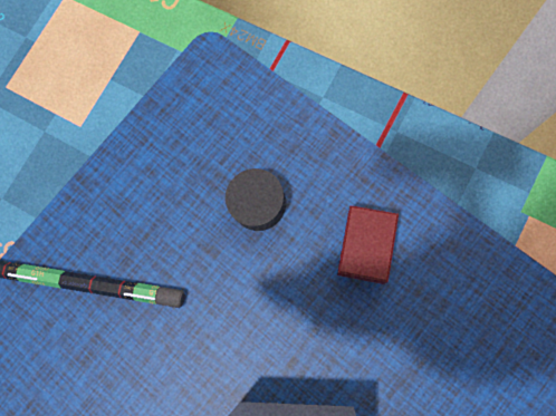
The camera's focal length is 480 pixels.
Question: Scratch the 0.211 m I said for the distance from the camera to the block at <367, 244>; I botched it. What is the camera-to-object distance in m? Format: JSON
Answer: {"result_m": 0.254}

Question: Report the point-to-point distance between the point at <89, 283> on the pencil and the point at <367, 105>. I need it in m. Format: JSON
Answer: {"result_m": 0.197}

